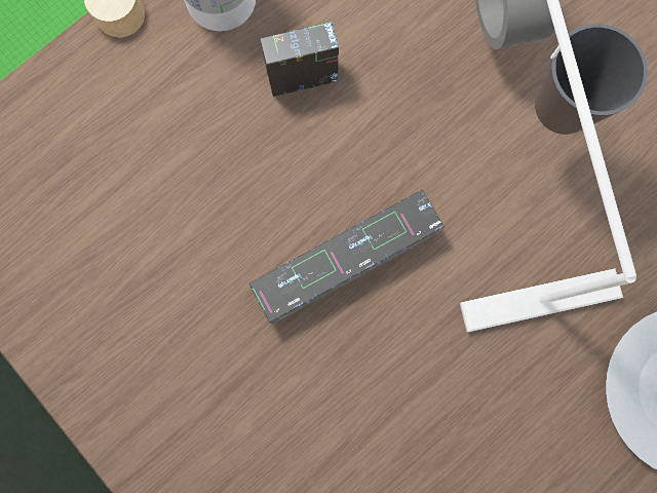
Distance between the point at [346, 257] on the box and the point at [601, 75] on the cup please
About 279mm.
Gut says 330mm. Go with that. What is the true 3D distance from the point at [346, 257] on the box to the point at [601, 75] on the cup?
About 279mm.
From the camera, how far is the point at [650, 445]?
About 704mm.
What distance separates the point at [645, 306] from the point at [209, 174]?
About 466mm.
